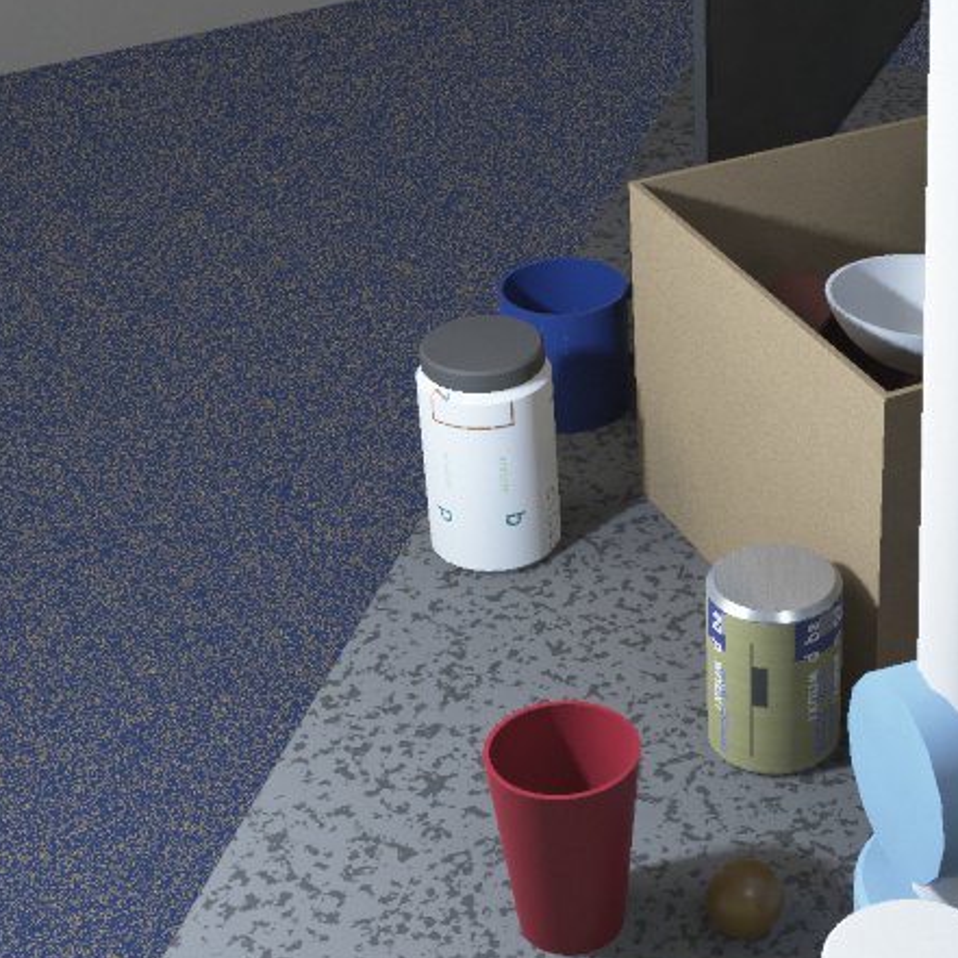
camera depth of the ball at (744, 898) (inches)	45
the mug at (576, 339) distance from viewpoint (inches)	61
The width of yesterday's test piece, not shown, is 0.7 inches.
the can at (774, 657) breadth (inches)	3
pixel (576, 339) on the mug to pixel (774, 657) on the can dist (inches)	16
